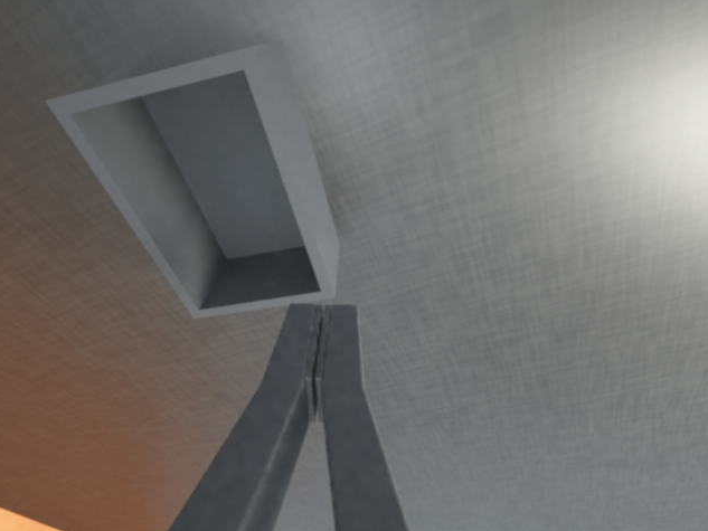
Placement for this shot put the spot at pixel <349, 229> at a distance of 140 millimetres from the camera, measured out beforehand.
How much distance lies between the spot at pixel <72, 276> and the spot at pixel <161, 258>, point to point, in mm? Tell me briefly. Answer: I get 87 millimetres.
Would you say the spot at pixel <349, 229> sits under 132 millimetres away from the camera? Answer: no
